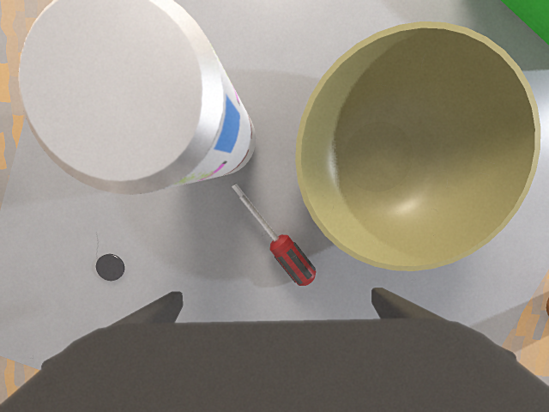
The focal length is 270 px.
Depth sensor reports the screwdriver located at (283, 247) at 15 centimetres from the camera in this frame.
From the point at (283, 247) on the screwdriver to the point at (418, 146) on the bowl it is 10 centimetres.
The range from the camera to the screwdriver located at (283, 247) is 15 centimetres.
